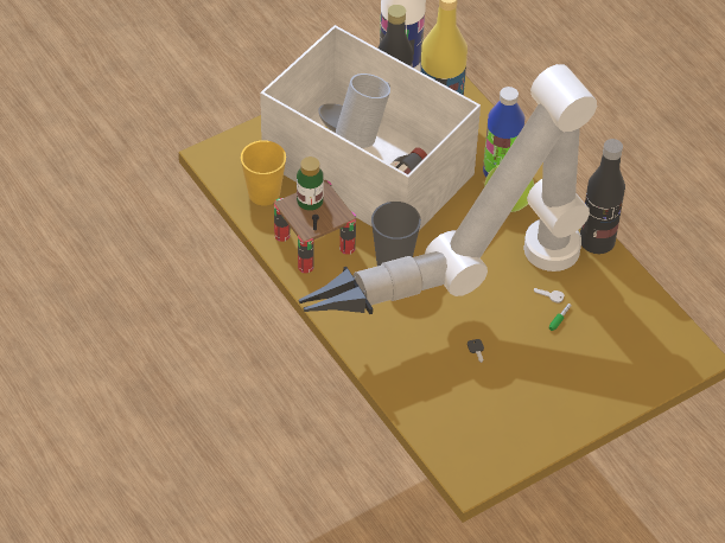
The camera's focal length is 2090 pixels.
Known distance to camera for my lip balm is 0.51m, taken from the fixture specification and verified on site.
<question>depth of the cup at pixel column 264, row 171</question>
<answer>The scene depth at the cup at pixel column 264, row 171 is 3.51m.</answer>
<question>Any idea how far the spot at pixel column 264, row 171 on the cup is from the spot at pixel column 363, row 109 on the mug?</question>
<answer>The distance from the spot at pixel column 264, row 171 on the cup to the spot at pixel column 363, row 109 on the mug is 0.22m.</answer>
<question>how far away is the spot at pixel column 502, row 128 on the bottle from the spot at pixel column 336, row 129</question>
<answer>The Euclidean distance from the spot at pixel column 502, row 128 on the bottle to the spot at pixel column 336, row 129 measures 0.27m.</answer>
